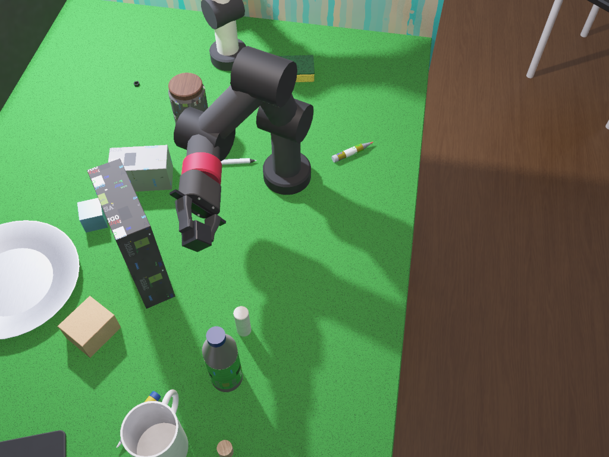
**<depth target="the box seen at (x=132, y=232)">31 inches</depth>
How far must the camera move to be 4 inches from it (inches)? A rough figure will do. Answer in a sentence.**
That would be 27 inches.

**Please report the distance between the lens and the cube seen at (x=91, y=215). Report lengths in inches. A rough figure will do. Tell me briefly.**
39 inches from the camera.

